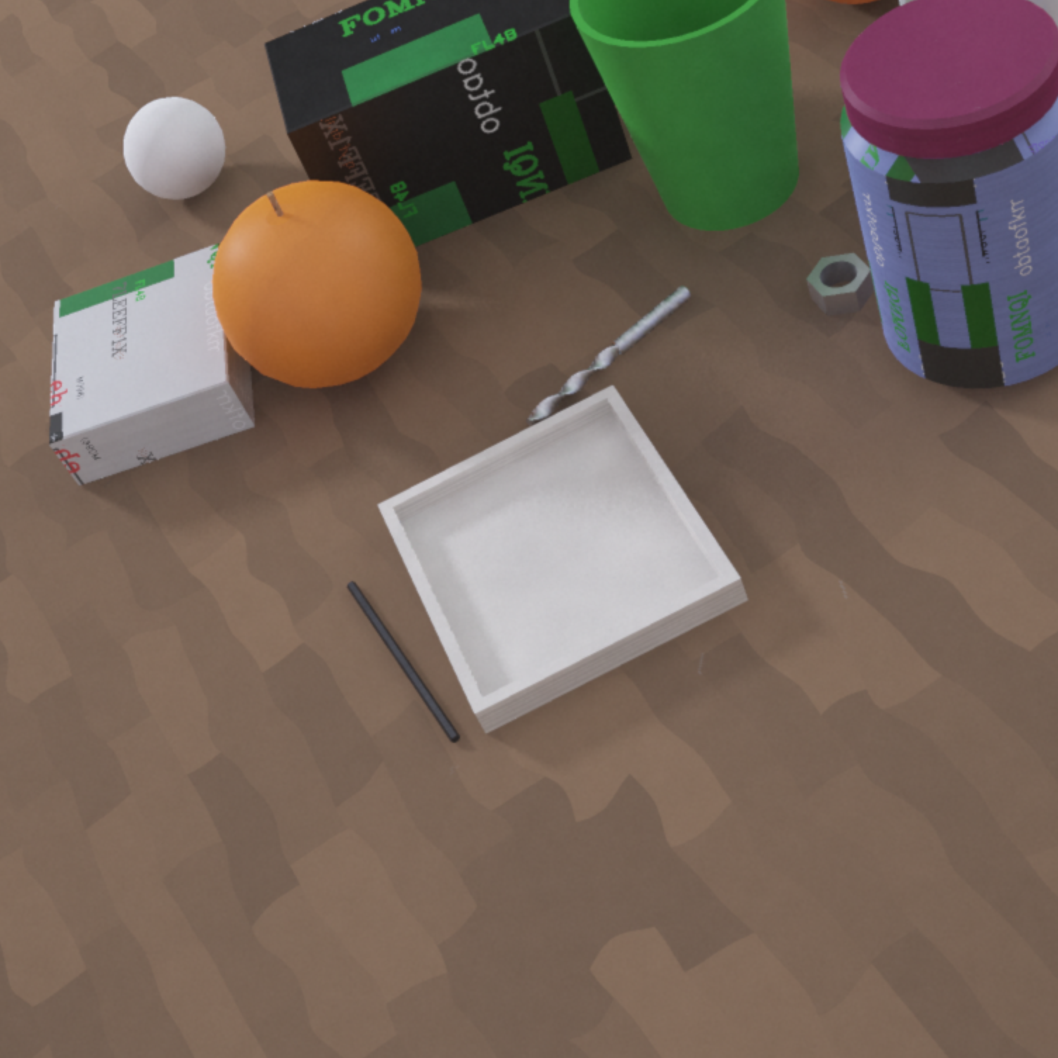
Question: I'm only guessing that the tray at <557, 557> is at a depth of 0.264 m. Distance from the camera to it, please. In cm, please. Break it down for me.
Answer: Actual size ~ 9.2 cm
Edge pixels: (431, 619), (683, 491)
Size in pixels = sqrt((683 - 431)**2 + (619 - 491)**2) = 283 px
Focal length ~ 1790 px
Depth = focal length * actual size / size in pixels = 1790 * 9.2 / 283 = 58.2 cm
